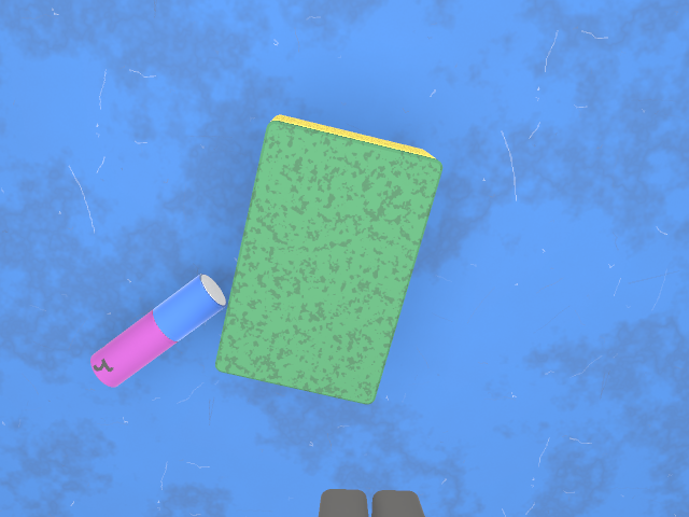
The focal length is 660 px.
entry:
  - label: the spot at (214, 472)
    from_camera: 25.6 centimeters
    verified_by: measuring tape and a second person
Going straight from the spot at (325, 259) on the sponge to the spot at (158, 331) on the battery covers 6.6 centimeters.
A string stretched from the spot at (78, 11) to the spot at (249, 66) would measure 5.7 centimeters.
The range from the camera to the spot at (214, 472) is 25.6 centimeters.
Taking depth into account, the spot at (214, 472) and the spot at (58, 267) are 9.8 centimeters apart.
